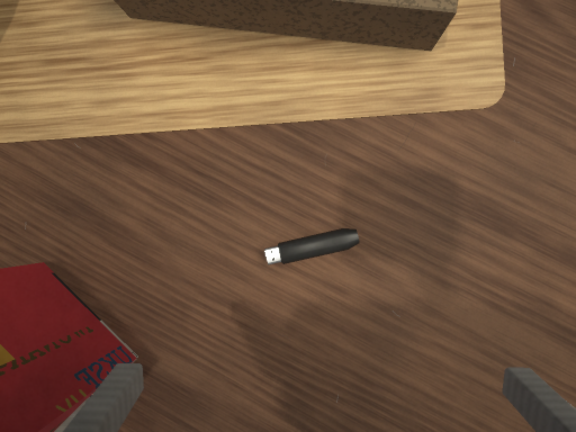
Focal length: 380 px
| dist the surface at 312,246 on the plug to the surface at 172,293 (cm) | 7.5 |
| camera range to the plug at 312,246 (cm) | 18 |
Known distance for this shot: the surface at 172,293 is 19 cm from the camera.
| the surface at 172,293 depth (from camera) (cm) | 19 |
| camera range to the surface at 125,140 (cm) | 19.3 |
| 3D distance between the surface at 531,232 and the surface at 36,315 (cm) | 22.2 |
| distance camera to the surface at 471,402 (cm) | 17.8 |
